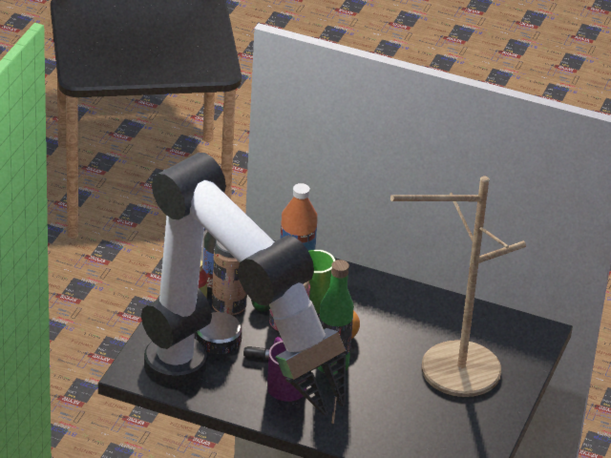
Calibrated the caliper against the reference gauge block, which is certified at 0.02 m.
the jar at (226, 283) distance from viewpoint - 4.44 m.
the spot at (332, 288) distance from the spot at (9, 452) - 1.07 m.
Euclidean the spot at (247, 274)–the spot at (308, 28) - 2.95 m.
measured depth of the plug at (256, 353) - 4.39 m.
